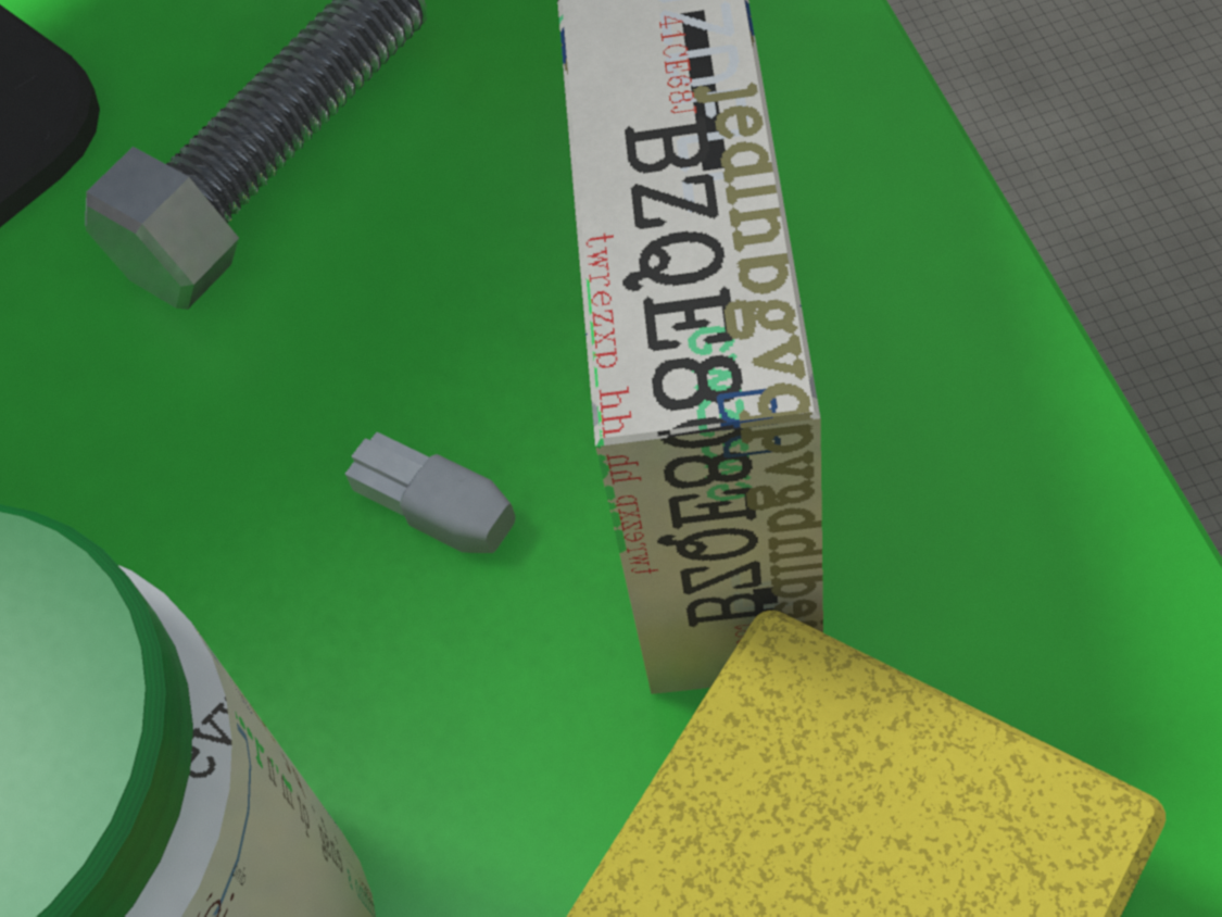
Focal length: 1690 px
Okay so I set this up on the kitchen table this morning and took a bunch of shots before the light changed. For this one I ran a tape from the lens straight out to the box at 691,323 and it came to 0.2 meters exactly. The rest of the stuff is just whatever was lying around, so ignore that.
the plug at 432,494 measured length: 0.03 meters
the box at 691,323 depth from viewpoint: 0.2 meters
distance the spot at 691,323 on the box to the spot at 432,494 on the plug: 0.08 meters
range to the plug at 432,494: 0.27 meters
